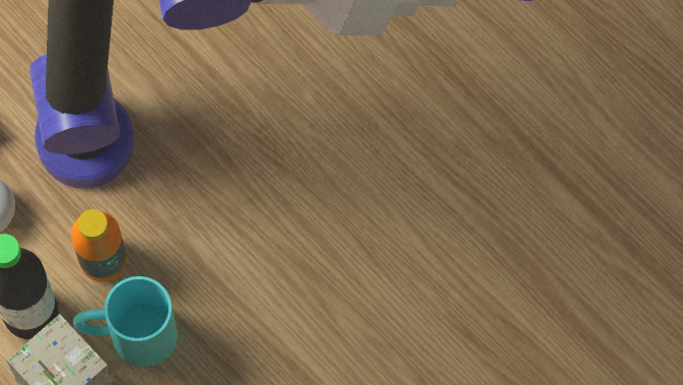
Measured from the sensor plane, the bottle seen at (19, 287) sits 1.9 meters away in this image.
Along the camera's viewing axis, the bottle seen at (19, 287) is 1.9 meters out.
